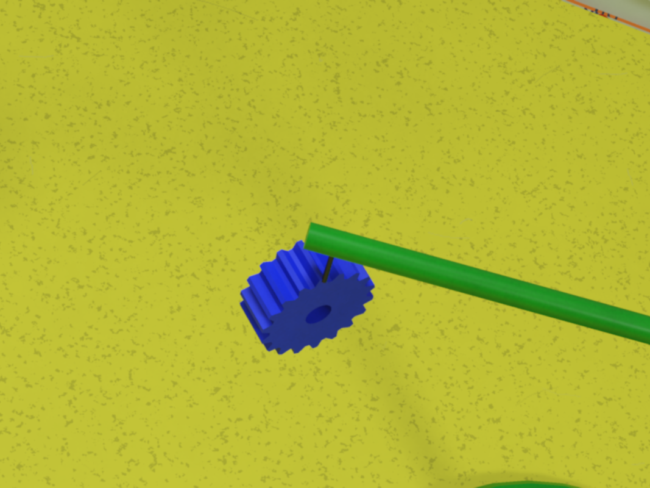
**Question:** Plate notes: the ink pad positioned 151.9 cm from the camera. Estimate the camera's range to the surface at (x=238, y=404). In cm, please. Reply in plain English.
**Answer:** Close to 79.3 cm.

